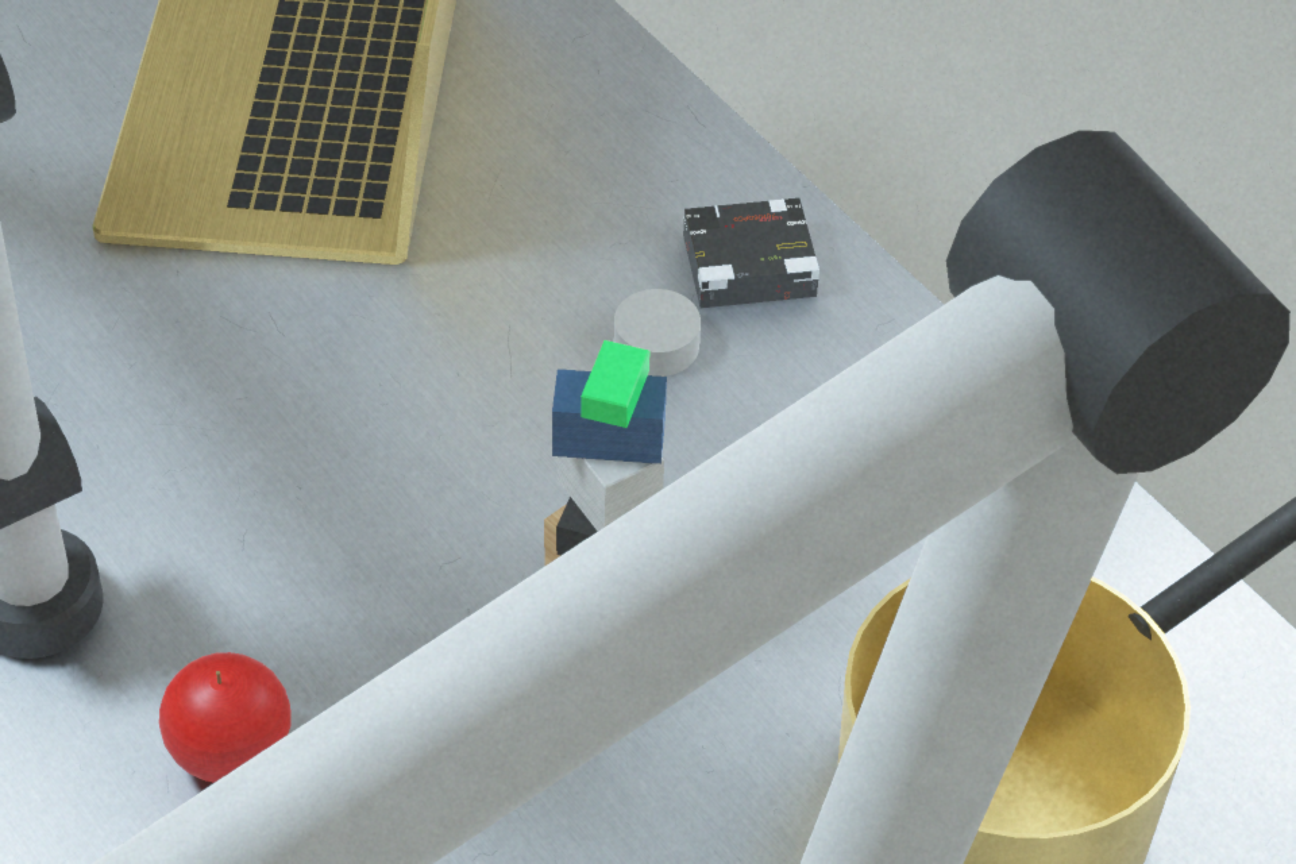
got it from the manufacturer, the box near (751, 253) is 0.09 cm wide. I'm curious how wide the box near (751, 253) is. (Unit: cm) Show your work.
0.09 cm can't be right, so I'll go by the picture.
Depth ~ 198.9 cm
Edge pixels: (688, 258), (812, 246)
Span in pixels = sqrt((812 - 688)**2 + (258 - 246)**2) = 125 px
Focal length ~ 2840 px
True span = depth * span in pixels / focal length = 198.9 * 125 / 2840 = 8.8 cm
